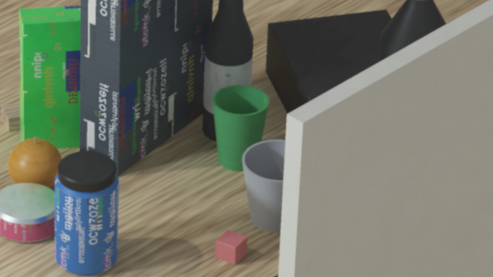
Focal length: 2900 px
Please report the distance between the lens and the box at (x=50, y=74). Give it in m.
3.6 m
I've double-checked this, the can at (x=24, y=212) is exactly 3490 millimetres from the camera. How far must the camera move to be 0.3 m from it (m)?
3.19 m
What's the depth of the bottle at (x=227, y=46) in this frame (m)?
3.6 m
